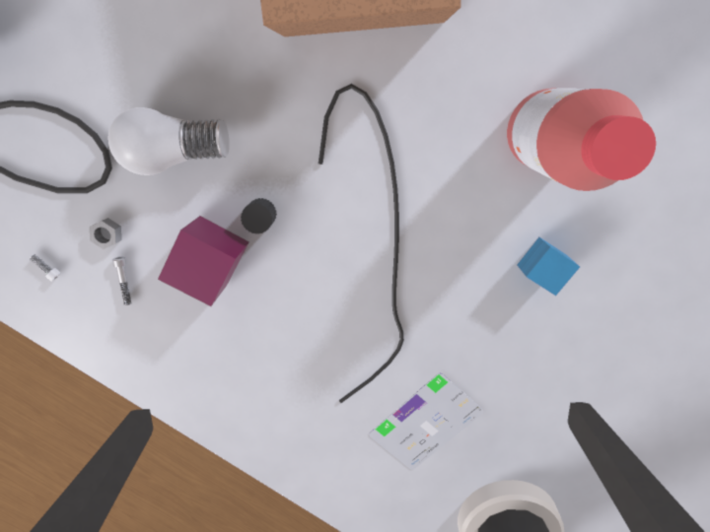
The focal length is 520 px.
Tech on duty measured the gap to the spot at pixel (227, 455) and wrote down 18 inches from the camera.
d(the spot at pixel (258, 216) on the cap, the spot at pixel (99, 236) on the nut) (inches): 5
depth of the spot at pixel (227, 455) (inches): 18
